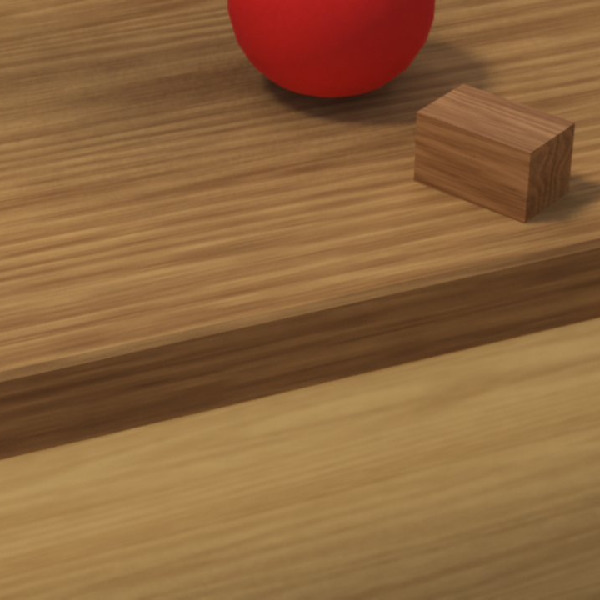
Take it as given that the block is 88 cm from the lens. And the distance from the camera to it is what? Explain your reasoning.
Depth: about 88.0 cm, as given
Answer: 88.0 cm
